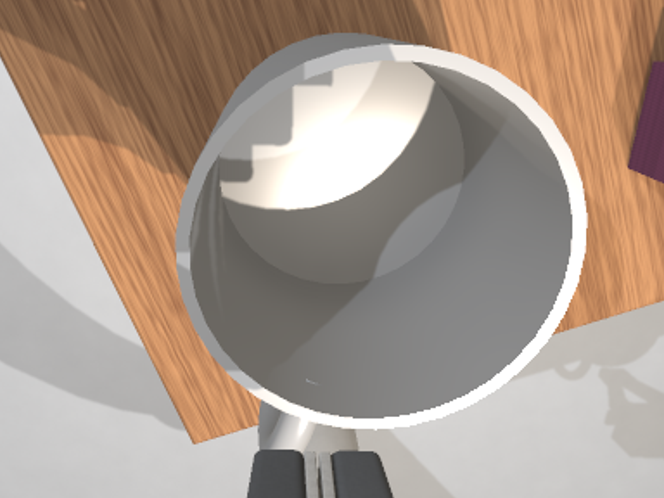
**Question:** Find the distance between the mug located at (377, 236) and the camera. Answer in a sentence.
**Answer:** The mug located at (377, 236) has a depth from the camera of 22.2cm.

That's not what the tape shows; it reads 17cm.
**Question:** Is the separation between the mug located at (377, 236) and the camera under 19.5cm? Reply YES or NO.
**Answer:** YES

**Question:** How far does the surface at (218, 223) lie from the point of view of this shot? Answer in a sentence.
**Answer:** Relative to the camera, the surface at (218, 223) sits at a depth of 14.6cm.

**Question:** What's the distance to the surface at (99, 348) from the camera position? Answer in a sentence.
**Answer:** The z-distance from the camera to the surface at (99, 348) is 70.3cm.

